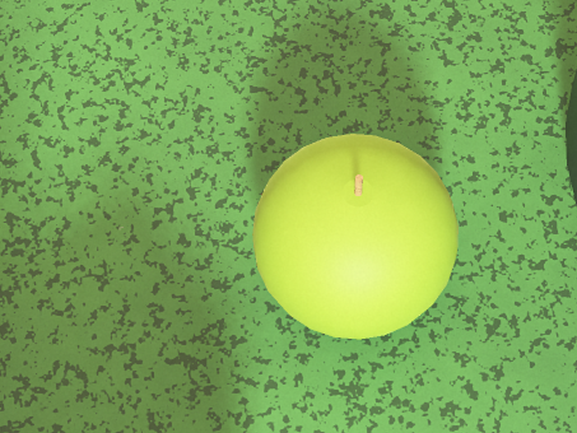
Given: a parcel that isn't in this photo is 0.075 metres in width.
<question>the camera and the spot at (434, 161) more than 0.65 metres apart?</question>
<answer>no</answer>
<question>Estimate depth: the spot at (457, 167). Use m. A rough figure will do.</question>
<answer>0.53</answer>
